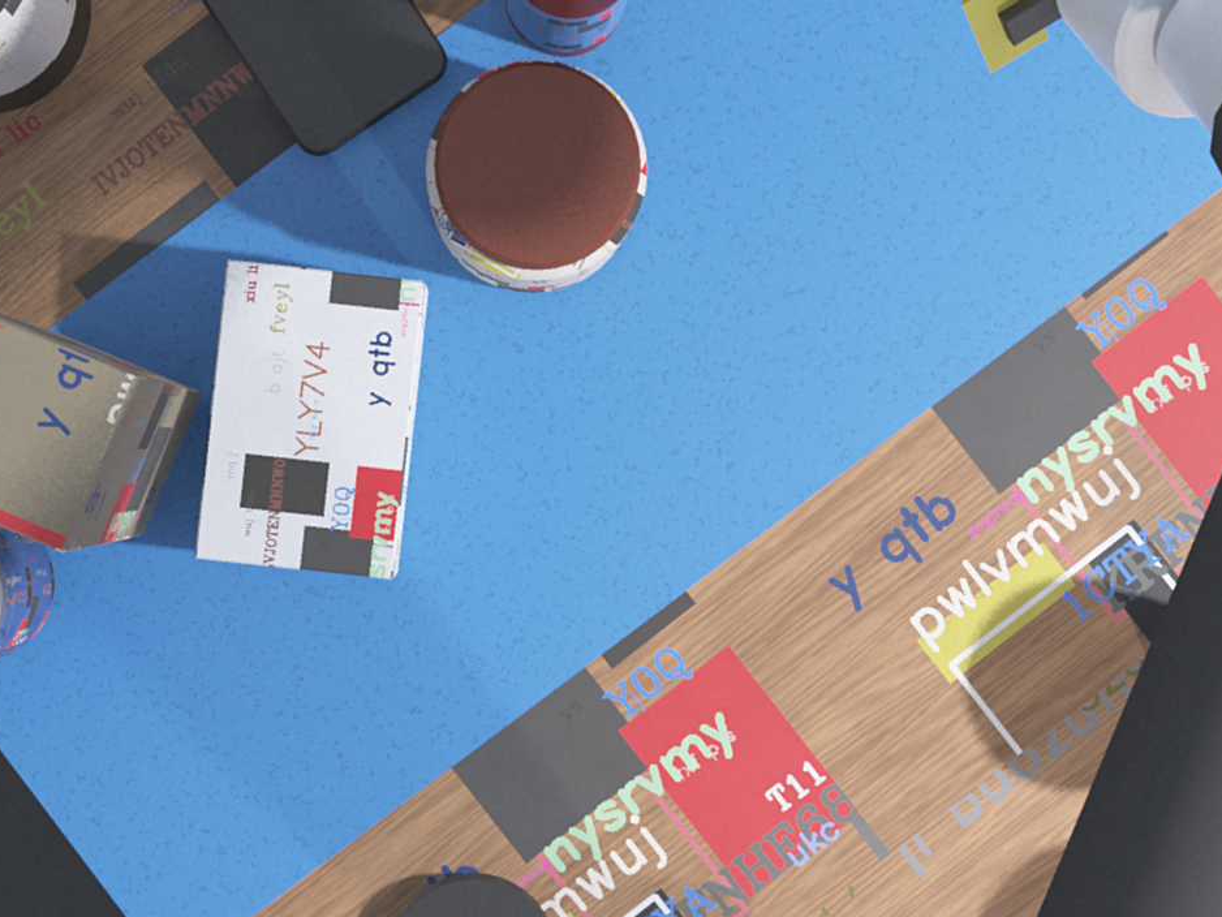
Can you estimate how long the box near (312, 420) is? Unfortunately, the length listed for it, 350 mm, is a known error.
120 mm
